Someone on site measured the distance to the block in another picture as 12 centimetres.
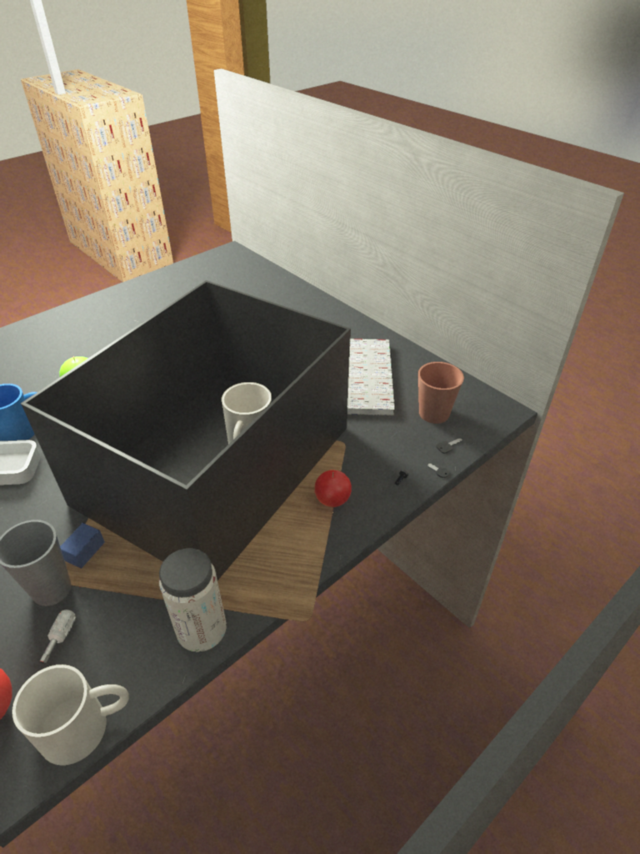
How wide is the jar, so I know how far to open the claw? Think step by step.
Distance ≈ 72.1 cm
Endpoints: (167, 608), (218, 591)
Size in the image = √((218 - 167)² + (608 - 591)²) = 54 px
Focal length ≈ 590 px
Actual size = distance · size in the image / focal length = 72.1 · 54 / 590 = 6.6 cm
